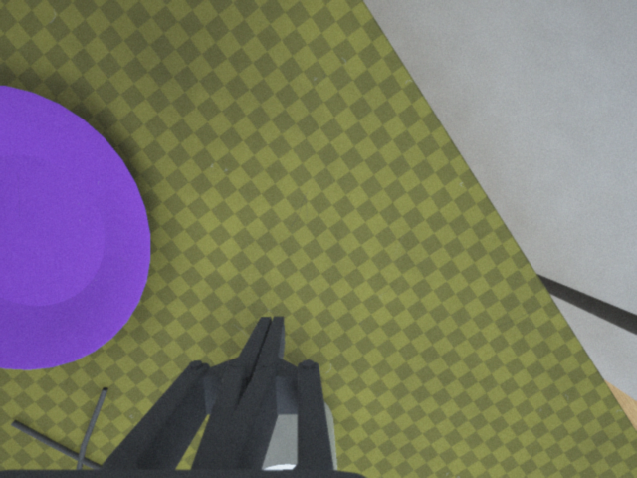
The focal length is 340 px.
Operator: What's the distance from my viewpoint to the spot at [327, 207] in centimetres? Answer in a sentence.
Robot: The z-distance from the camera to the spot at [327, 207] is 25.8 cm.
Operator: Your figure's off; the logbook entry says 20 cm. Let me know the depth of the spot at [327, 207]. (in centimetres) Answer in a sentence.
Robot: The distance from the camera to the spot at [327, 207] is 20 cm.
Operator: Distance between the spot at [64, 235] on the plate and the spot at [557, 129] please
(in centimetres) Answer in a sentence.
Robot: A string stretched from the spot at [64, 235] on the plate to the spot at [557, 129] would measure 35.7 cm.
